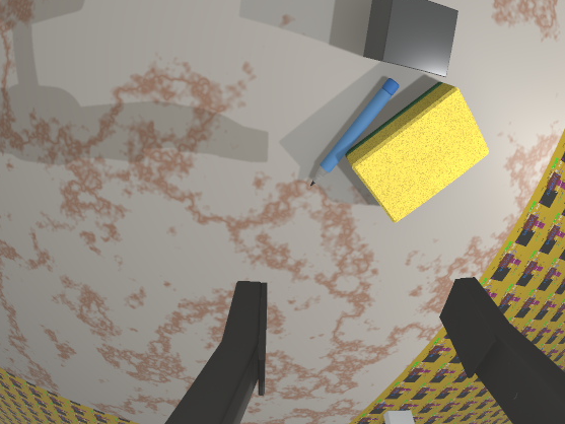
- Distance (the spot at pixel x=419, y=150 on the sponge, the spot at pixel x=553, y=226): 1331 millimetres
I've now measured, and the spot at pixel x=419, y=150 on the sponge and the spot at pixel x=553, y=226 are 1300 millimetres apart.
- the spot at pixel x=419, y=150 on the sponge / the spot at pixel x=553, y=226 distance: 1300 millimetres
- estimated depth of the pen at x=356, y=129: 219 millimetres
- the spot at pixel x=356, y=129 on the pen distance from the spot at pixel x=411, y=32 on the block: 78 millimetres
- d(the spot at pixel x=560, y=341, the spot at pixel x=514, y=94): 2226 millimetres
